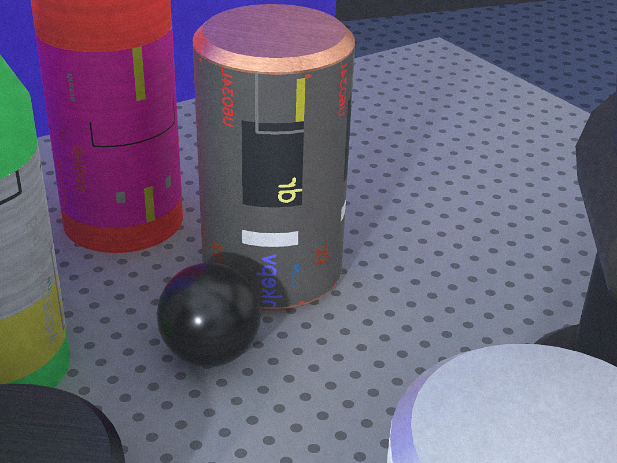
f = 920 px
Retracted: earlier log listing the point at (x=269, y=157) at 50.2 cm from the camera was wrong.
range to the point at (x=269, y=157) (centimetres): 36.7
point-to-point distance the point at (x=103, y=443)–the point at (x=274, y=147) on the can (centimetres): 13.3
